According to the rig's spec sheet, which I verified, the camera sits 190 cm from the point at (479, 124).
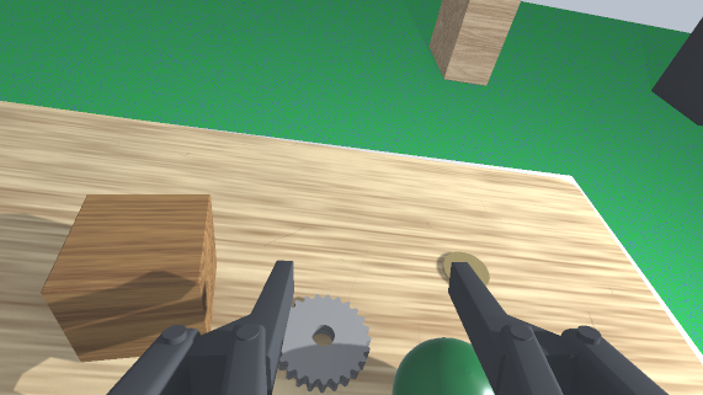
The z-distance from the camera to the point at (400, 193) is 27 cm.
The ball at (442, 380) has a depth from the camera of 13 cm.
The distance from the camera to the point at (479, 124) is 190 cm.
